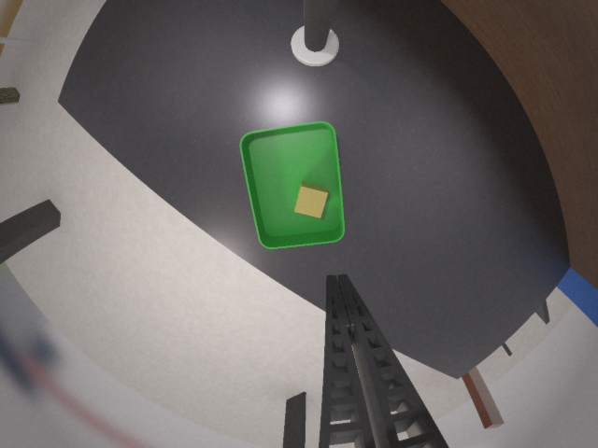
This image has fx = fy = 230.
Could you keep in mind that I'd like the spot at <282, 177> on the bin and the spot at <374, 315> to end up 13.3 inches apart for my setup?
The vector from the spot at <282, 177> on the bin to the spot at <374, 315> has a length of 17.6 inches.
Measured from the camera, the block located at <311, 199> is 16.7 inches away.
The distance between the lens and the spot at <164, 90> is 15.5 inches.
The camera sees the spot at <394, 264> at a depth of 20.9 inches.
